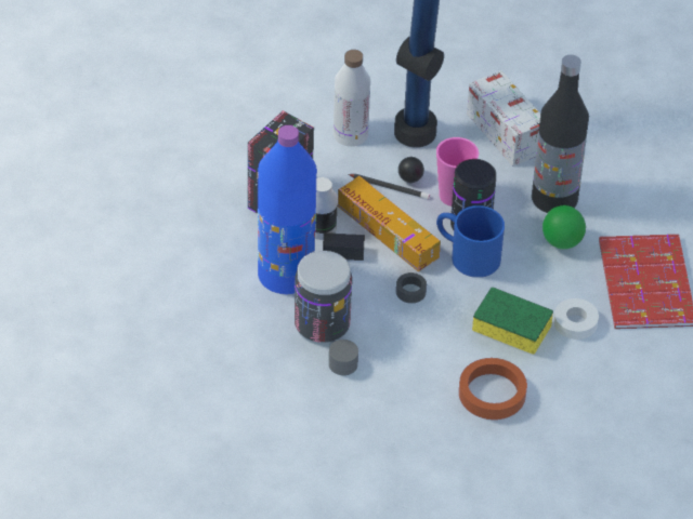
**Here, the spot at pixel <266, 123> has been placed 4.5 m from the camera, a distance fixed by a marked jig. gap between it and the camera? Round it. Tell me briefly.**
The spot at pixel <266, 123> sits 4.5 m from the camera.

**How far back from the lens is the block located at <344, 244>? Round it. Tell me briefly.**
The block located at <344, 244> sits 4.3 m from the camera.

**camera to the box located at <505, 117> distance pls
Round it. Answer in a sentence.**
Relative to the camera, the box located at <505, 117> sits at a depth of 4.4 m.

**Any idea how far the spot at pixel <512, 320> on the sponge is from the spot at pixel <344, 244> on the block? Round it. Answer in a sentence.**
Between the spot at pixel <512, 320> on the sponge and the spot at pixel <344, 244> on the block, the distance is 0.3 m.

